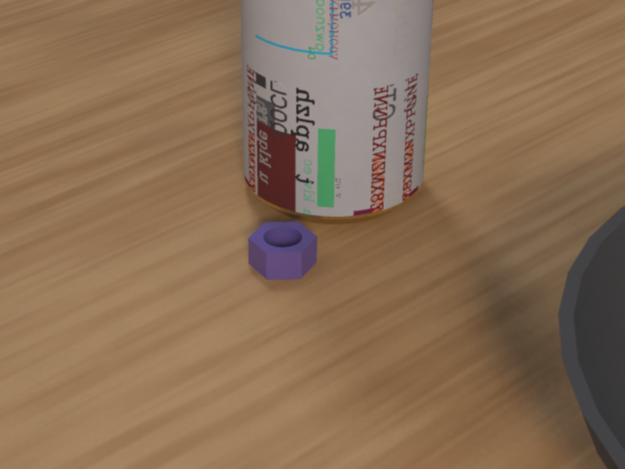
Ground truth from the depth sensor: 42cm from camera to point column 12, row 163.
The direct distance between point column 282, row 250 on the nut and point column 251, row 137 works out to 4.2cm.
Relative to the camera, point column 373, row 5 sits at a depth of 35.5cm.
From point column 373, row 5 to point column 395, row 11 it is 0.7cm.
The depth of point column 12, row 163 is 42cm.
